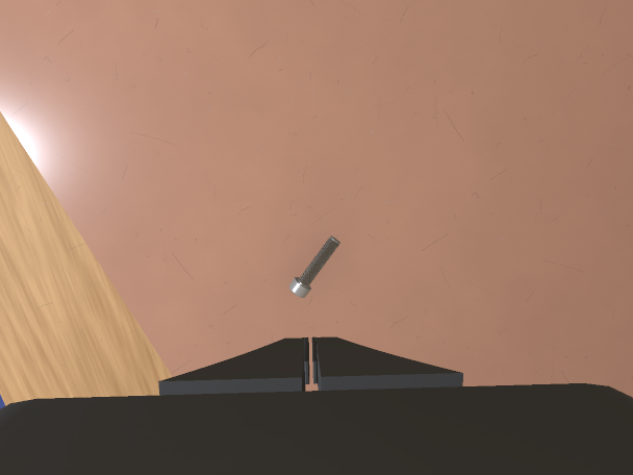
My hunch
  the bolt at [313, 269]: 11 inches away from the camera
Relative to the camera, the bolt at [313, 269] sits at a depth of 10 inches.
